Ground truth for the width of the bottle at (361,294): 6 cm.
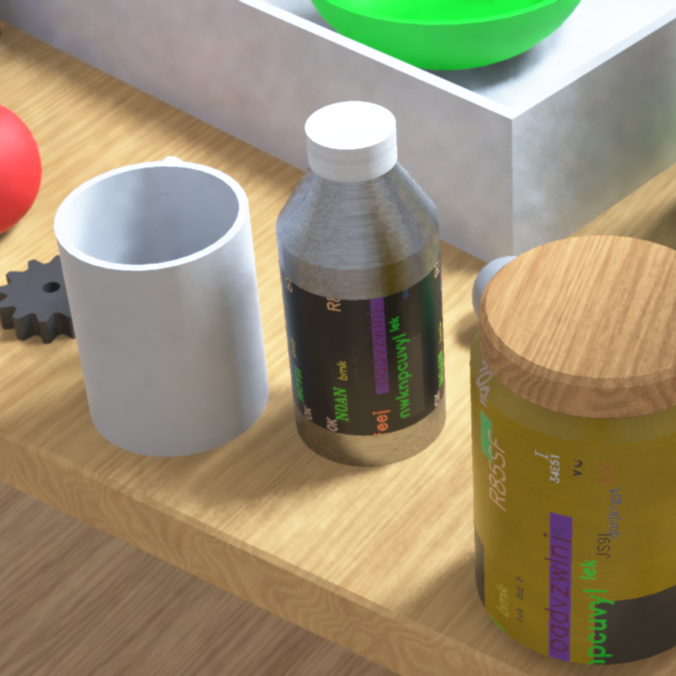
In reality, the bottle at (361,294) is 6 cm wide.
